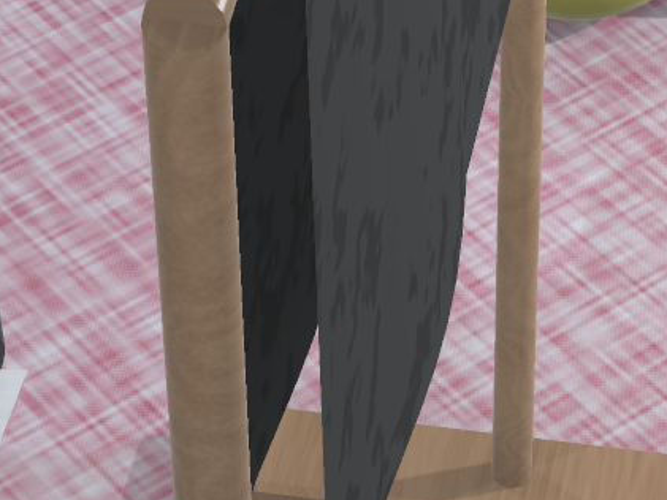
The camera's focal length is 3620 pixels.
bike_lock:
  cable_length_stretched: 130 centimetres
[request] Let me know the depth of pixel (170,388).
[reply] 45.6 centimetres
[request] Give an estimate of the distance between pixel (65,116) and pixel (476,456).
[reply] 18.6 centimetres
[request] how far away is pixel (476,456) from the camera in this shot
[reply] 92.6 centimetres
